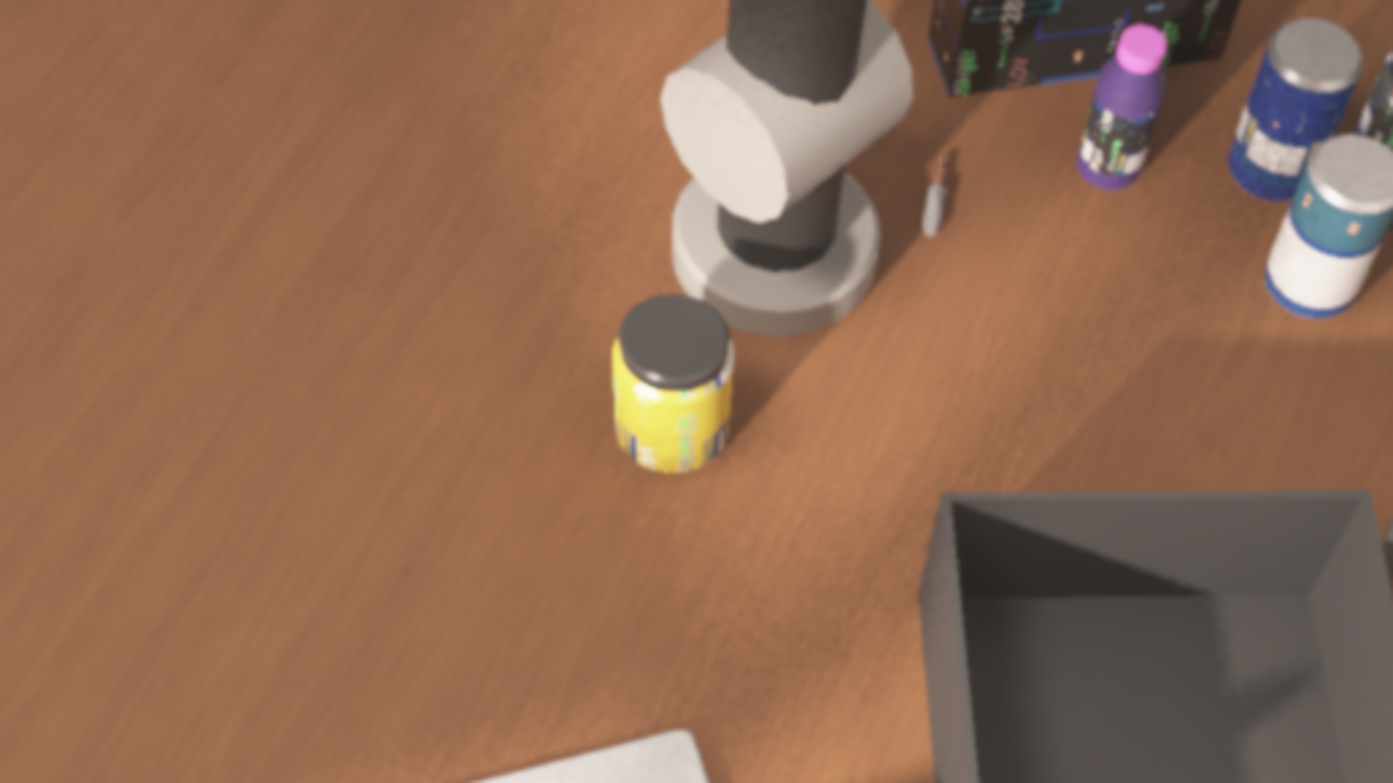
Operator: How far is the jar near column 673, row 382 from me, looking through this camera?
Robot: 4.2 ft
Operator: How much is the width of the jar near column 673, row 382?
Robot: 0.2 ft
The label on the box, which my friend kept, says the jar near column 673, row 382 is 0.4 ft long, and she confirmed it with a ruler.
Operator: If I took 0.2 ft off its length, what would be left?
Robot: 0.2 ft
